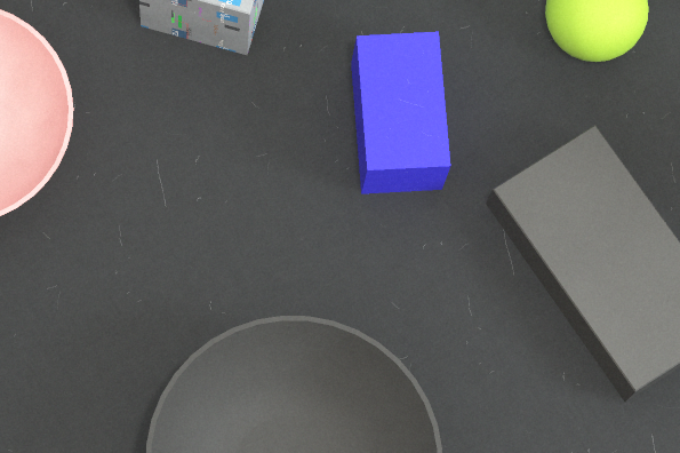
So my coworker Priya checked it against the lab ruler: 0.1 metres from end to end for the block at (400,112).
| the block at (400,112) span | 0.1 metres |
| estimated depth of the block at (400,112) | 1.4 metres |
